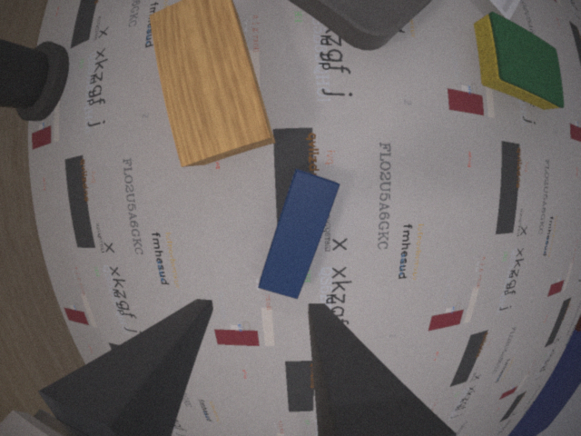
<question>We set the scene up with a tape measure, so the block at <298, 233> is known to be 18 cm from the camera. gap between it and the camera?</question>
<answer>18 cm from the camera.</answer>
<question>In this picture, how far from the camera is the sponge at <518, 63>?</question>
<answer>Depth: 13.5 cm.</answer>
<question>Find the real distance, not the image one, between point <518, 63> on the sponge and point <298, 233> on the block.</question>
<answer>Straight line: 24.5 cm.</answer>
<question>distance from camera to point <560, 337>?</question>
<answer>It's 24.4 cm away.</answer>
